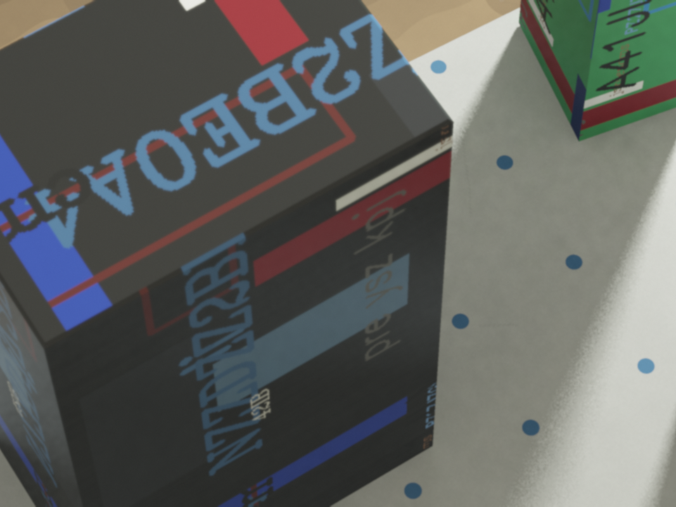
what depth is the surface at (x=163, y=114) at About 51.1 cm.
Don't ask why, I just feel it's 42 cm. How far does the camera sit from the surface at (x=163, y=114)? Roughly 51.1 cm from the viewpoint.
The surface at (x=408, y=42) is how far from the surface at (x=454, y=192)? It comes to 84.5 cm.
